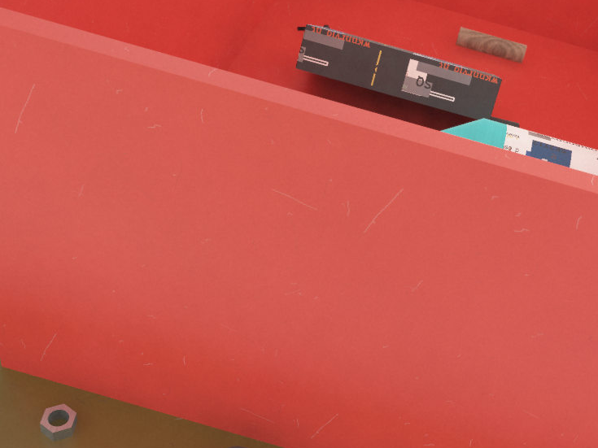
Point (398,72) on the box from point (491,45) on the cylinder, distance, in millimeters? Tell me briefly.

Looks like 200 millimeters.

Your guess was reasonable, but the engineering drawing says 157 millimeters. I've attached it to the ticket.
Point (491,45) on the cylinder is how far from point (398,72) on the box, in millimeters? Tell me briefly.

157 millimeters

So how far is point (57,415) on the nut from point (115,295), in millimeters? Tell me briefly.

69 millimeters

